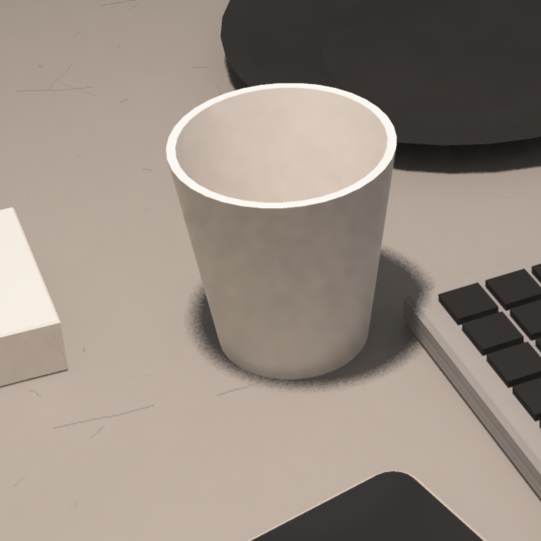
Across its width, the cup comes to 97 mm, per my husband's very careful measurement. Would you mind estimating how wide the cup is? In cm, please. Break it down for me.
Actual size ≈ 9.7 cm (your figure)
No estimate is needed, so the answer is 9.7 cm.
